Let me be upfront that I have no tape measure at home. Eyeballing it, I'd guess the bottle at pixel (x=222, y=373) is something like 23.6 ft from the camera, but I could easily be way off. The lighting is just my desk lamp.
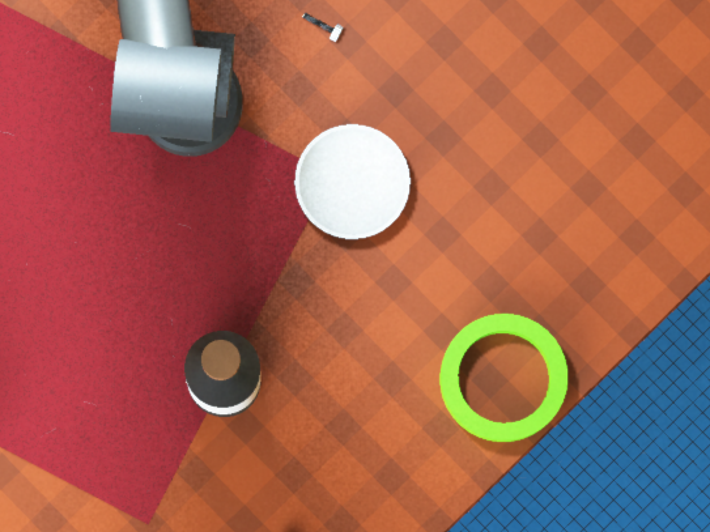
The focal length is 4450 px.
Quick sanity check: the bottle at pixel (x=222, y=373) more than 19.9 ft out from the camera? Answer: No
